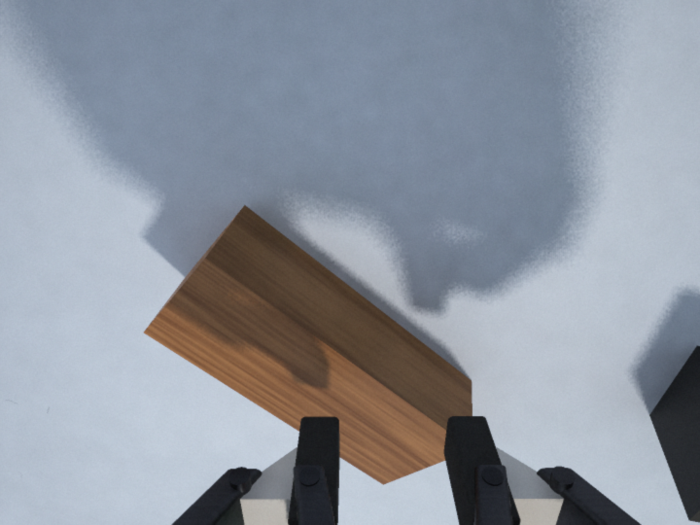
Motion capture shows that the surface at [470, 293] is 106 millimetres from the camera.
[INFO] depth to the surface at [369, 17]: 76 millimetres
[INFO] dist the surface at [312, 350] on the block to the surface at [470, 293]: 39 millimetres
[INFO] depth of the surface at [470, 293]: 106 millimetres
